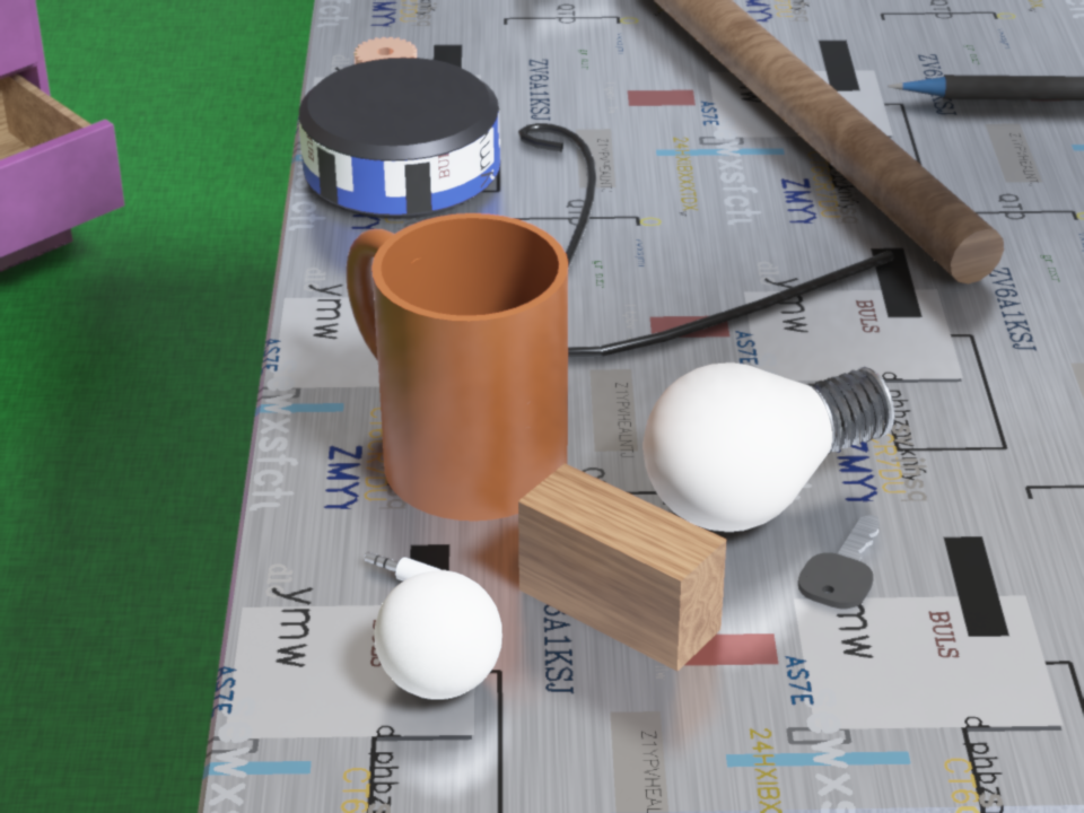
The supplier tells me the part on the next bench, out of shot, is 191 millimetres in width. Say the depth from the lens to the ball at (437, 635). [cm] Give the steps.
Real size ~ 3.9 cm
Edge pixels: (393, 680), (482, 590)
Size in the image = sqrt((482 - 393)**2 + (680 - 590)**2) = 127 px
Focal length ~ 2210 px
Distance = focal length * real size / size in the image = 2210 * 3.9 / 127 = 67.9 cm
